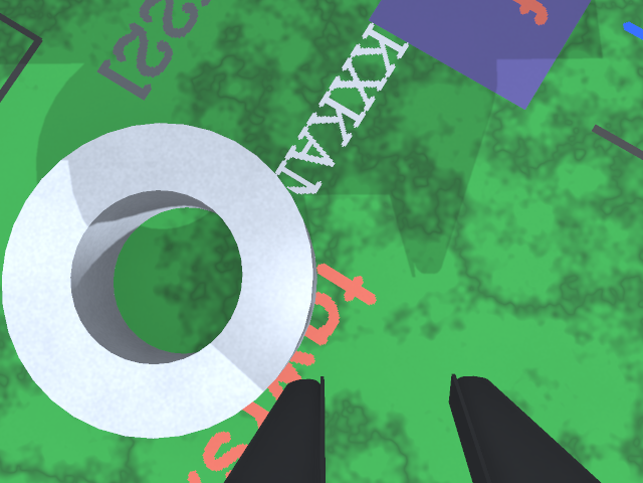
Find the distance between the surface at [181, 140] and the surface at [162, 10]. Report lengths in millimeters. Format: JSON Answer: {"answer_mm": 43}
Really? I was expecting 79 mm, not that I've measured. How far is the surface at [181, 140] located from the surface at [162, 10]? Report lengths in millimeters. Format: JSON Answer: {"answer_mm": 43}
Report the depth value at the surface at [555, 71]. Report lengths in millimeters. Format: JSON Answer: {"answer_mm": 120}
